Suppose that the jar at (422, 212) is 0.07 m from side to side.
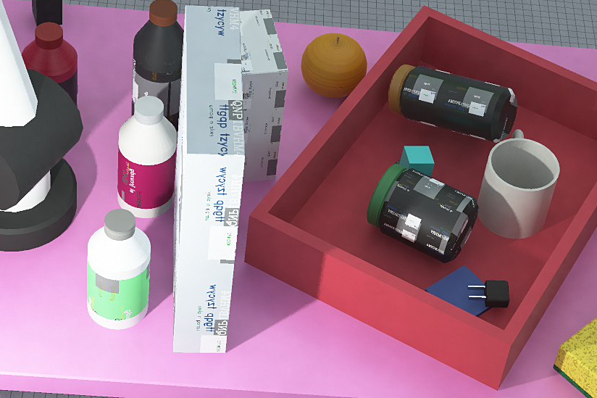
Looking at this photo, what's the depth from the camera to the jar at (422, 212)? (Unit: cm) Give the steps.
Physical size ≈ 7.0 cm (as stated)
Opposite edges: (406, 244), (437, 180)
Size in the image = √((437 - 406)² + (244 - 180)²) = 71 px
Focal length ≈ 1670 px
Depth = focal length × physical size / size in the image = 1670 × 7.0 / 71 = 164.6 cm
